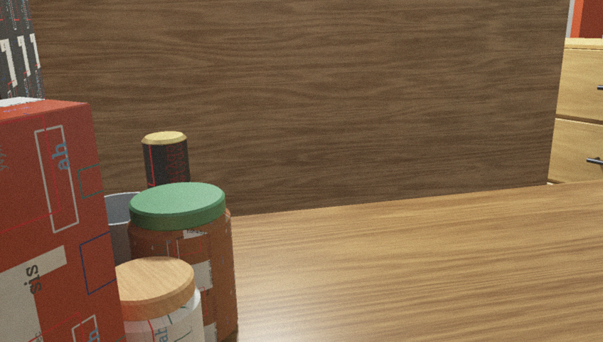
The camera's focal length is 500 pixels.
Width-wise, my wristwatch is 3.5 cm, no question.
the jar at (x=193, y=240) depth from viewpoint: 39 cm.
